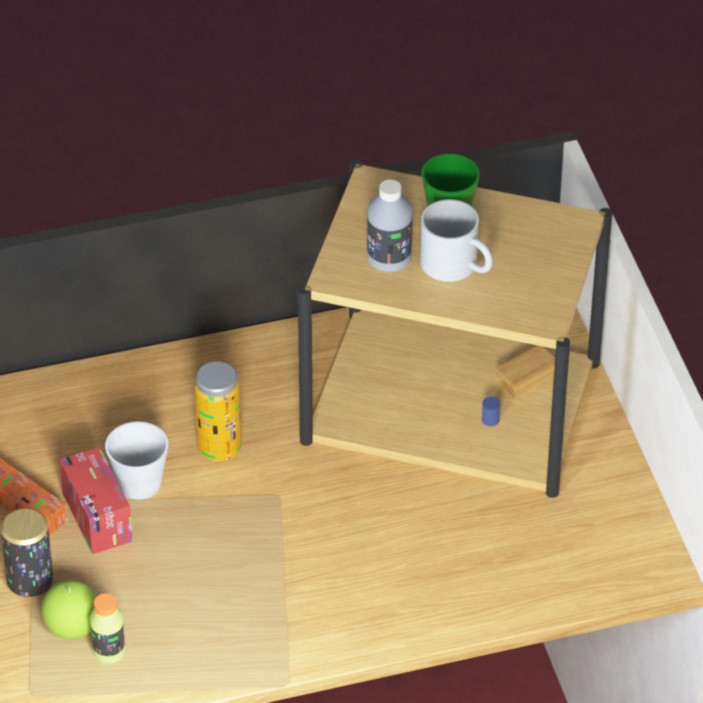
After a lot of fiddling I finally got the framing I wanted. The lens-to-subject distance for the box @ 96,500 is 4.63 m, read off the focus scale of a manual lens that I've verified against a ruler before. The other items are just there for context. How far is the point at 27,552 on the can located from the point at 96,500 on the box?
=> 0.15 m
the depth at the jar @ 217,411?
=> 4.7 m
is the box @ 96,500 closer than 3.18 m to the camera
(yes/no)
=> no
